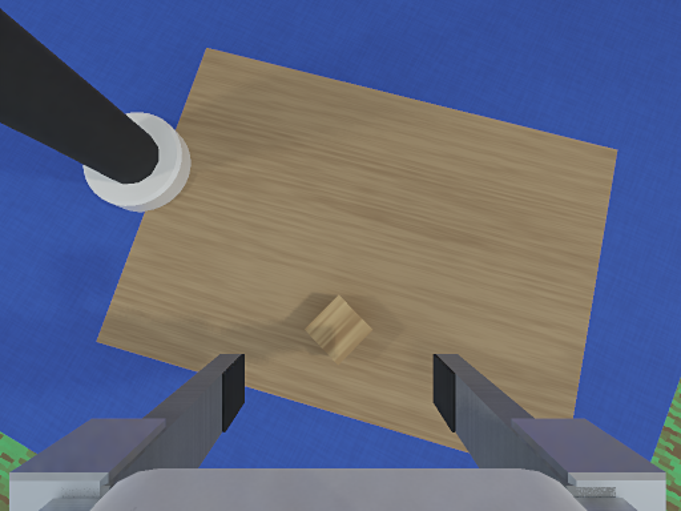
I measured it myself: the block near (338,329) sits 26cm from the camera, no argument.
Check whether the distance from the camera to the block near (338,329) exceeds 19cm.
Yep.
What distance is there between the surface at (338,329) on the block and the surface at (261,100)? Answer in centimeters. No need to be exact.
About 25cm.
